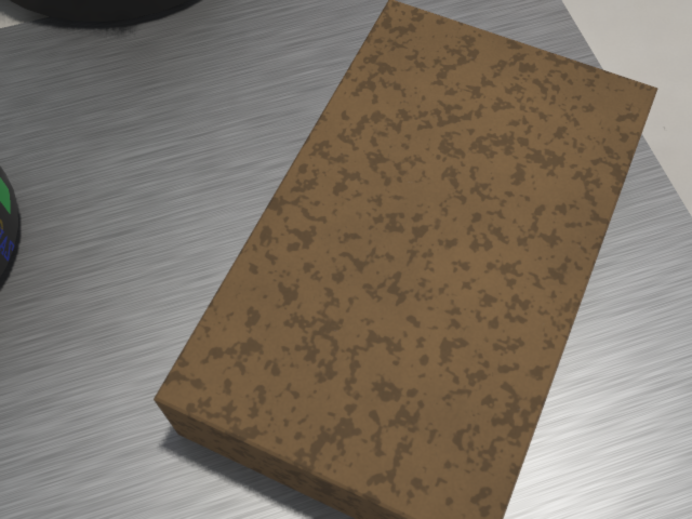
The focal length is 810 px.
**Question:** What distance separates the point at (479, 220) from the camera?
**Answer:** The distance between the lens and the point at (479, 220) is 24.1 cm.

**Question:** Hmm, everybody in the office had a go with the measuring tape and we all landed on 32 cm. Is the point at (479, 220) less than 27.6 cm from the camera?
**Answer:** Nope

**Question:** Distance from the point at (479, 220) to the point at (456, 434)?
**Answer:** The direct distance between the point at (456, 434) and the point at (479, 220) works out to 8.7 cm.

